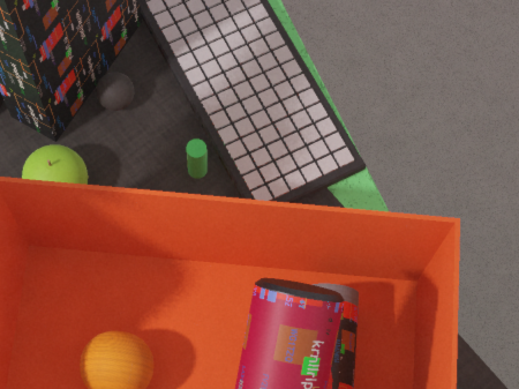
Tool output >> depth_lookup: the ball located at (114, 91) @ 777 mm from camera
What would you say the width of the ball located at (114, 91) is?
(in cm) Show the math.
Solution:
Distance = 77.7 cm (given)
Edges: (102, 77), (128, 104)
Apparent size = √((128 - 102)² + (104 - 77)²) = 37 px
Focal length ≈ 980 px
Real size = distance × apparent size / focal length = 77.7 × 37 / 980 = 2.9 cm
